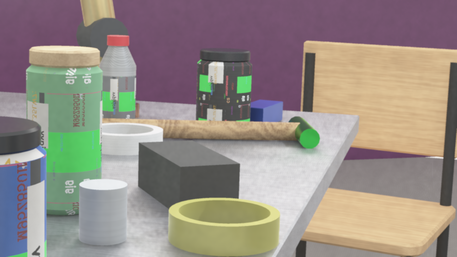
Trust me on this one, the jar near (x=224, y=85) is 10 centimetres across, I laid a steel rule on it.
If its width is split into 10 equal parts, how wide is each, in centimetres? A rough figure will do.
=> 1
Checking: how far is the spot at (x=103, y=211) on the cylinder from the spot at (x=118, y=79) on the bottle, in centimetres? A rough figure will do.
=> 67
